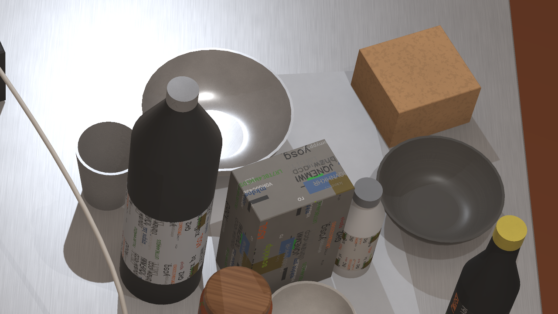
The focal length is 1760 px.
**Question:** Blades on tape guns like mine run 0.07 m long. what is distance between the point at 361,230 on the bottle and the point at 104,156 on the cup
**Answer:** Roughly 0.3 m.

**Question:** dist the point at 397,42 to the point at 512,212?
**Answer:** Roughly 0.24 m.

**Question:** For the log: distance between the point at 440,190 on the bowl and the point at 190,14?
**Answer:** Roughly 0.37 m.

